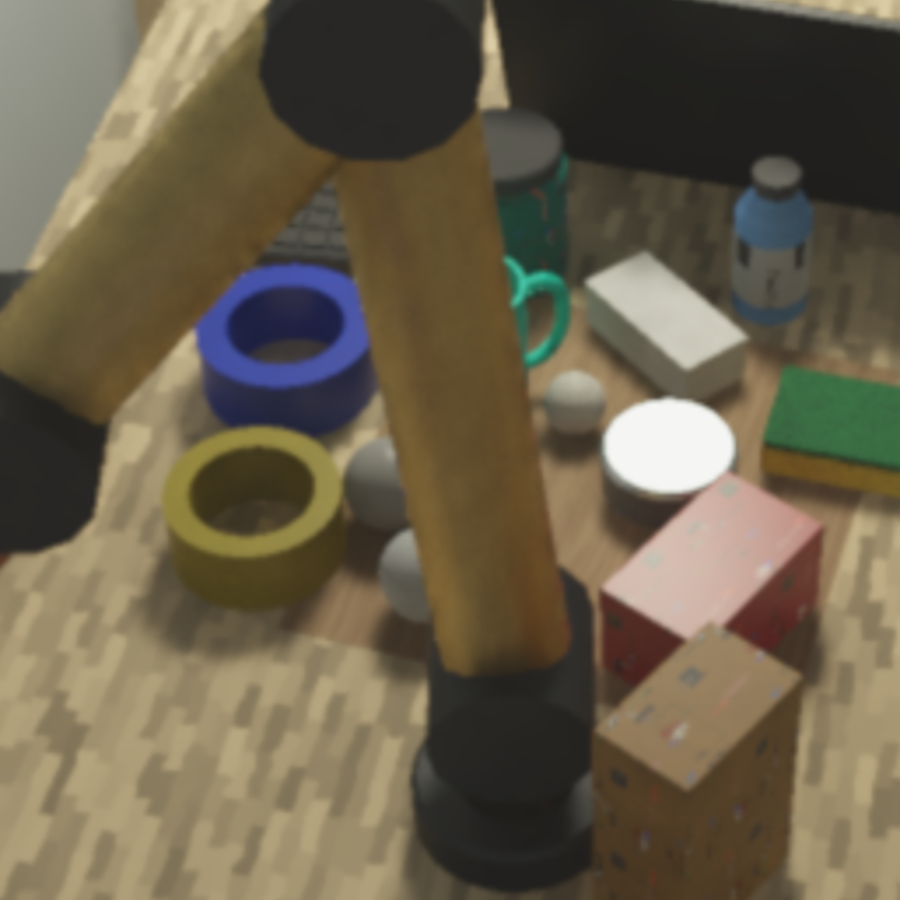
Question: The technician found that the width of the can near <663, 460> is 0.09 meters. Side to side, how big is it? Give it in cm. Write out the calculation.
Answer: True span: about 9.0 cm, as given
No estimate is needed, so the answer is 9.0 cm.
